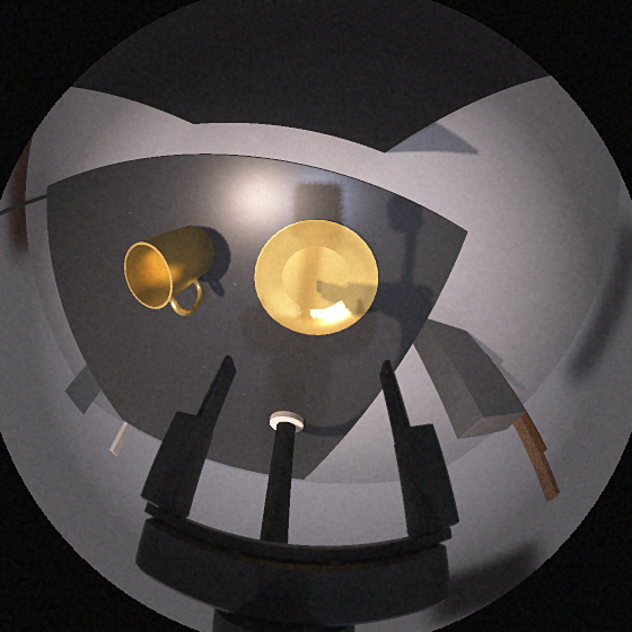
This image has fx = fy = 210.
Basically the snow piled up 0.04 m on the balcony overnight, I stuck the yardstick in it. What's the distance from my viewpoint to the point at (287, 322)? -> Approximately 0.33 m.
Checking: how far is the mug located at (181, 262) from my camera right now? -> That's 0.206 m.
